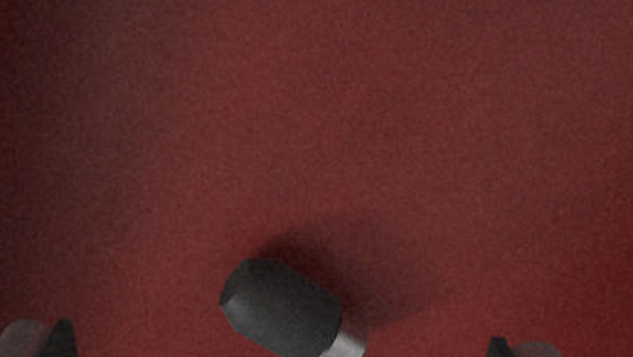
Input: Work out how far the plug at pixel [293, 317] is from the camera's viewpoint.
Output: ~0.152 m
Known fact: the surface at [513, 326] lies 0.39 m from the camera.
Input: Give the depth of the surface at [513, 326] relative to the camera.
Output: 0.39 m
